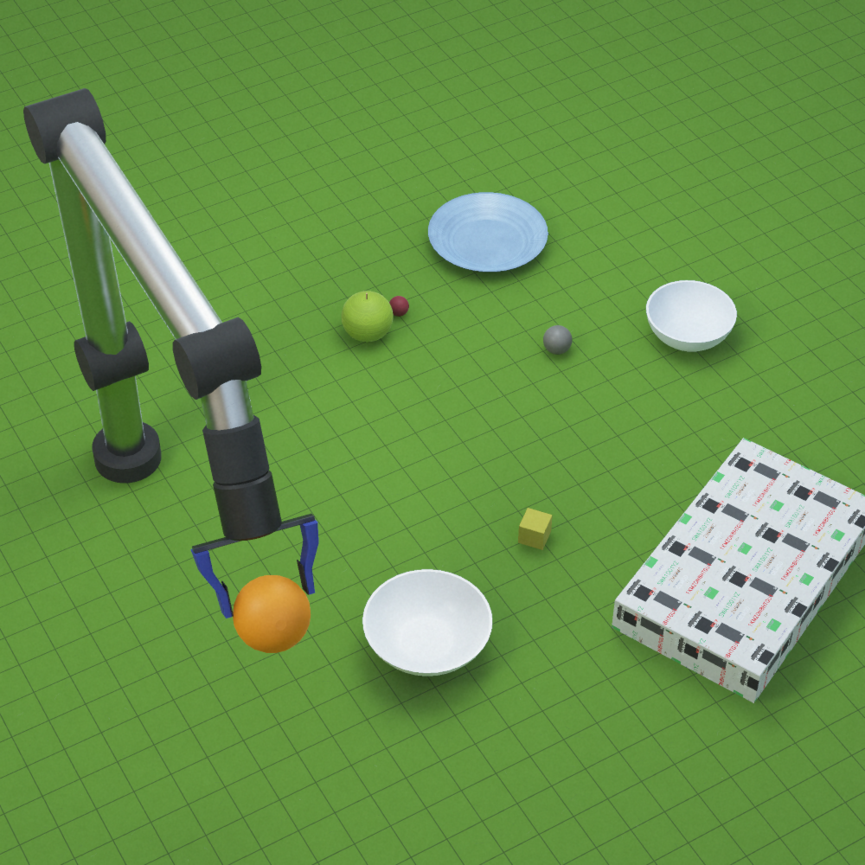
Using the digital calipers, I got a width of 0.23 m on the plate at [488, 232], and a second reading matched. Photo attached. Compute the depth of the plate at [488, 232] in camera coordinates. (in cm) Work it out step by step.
Actual size = 23.0 cm (as stated)
Opposite edges: (428, 231), (547, 231)
Apparent size = 547 - 428 = 119 px
Focal length ≈ 1940 px
Distance = focal length · actual size / apparent size = 1940 · 23.0 / 119 = 375.0 cm
